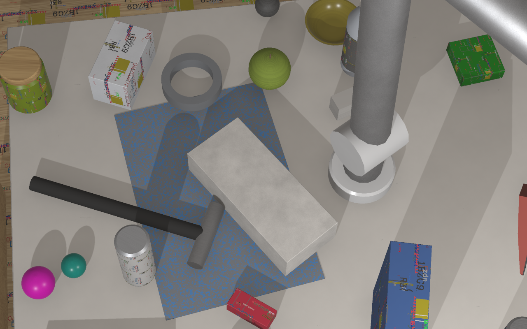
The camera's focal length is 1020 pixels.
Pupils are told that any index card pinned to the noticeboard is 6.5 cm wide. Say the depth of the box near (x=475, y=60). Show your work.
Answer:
Physical size ~ 8.4 cm
Endpoints: (452, 65), (498, 55)
Apparent size = sqrt((498 - 452)**2 + (65 - 55)**2) = 47 px
Depth = focal length * physical size / apparent size = 1020 * 8.4 / 47 = 182.3 cm
